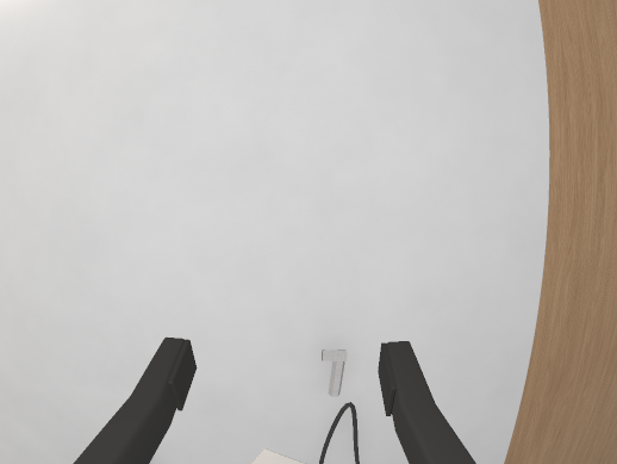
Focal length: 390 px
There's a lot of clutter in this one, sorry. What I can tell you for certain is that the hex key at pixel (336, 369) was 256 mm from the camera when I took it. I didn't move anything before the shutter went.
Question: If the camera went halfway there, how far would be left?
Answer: That would be 128 mm.

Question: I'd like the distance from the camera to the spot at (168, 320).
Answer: Depth: 248 mm.

